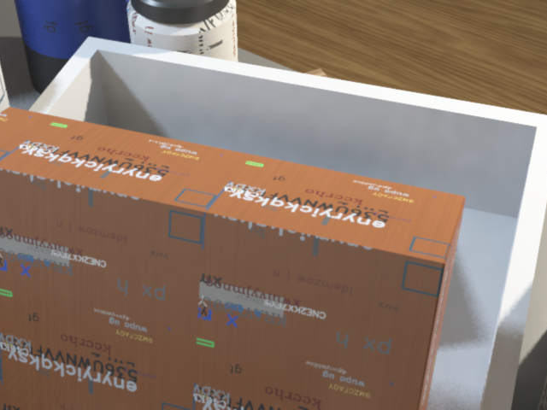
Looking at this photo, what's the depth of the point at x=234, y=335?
about 0.397 m

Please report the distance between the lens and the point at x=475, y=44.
about 2.193 m

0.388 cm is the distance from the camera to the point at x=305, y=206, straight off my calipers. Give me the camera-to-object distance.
That 0.388 cm doesn't fit this picture. I'd estimate 0.388 m.

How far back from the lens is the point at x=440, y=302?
about 0.381 m

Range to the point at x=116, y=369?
about 0.422 m

